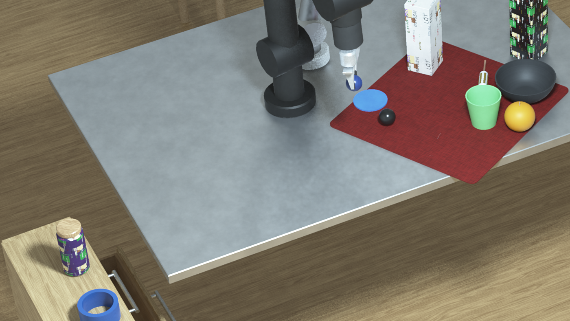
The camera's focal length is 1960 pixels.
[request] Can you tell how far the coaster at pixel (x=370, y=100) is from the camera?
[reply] roughly 501 cm
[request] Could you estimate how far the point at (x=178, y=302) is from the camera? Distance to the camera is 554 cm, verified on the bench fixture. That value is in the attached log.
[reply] 554 cm
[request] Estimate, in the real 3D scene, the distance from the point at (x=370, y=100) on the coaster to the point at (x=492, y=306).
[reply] roughly 78 cm
